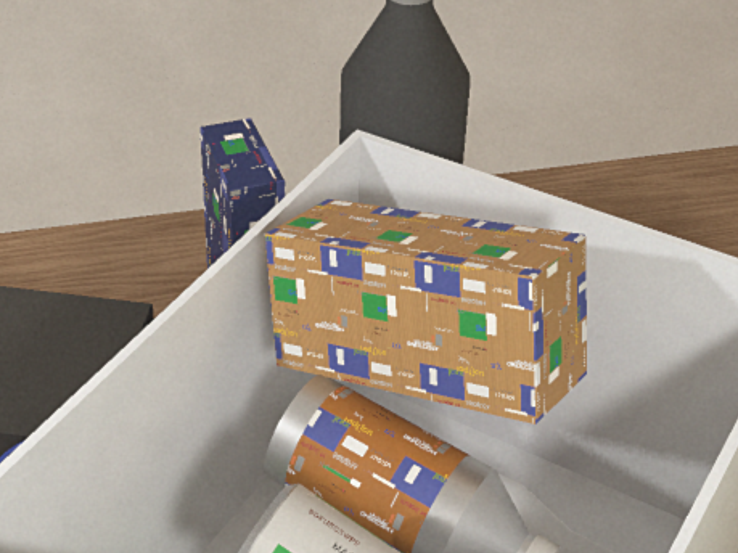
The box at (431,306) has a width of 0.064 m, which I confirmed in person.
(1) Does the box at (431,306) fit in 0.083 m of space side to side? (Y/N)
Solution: Y
